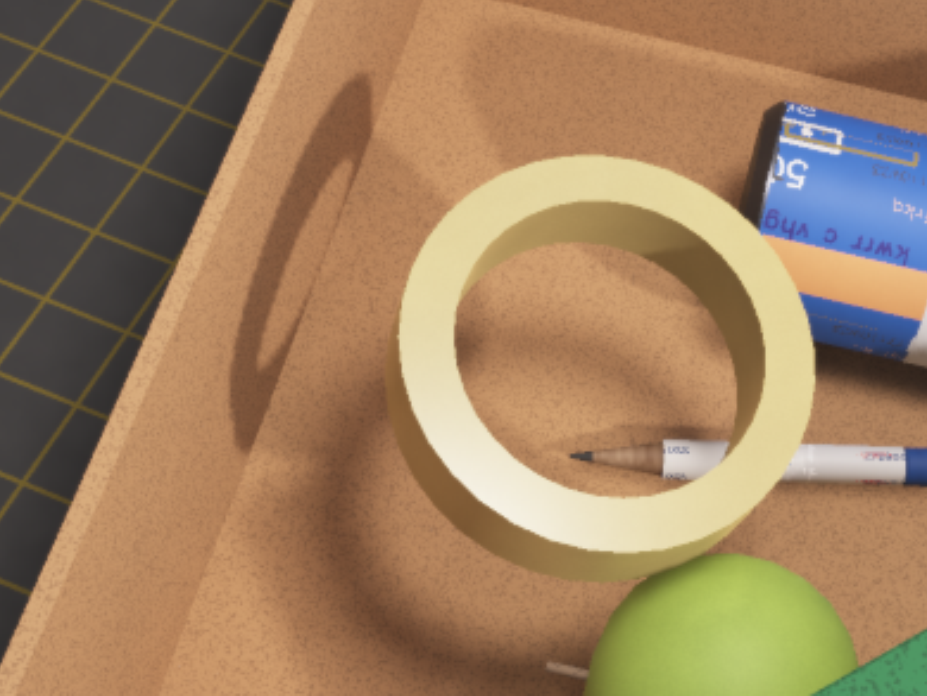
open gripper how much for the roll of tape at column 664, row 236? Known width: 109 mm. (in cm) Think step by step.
True size ~ 10.9 cm (as stated)
So the width is 10.9 cm.
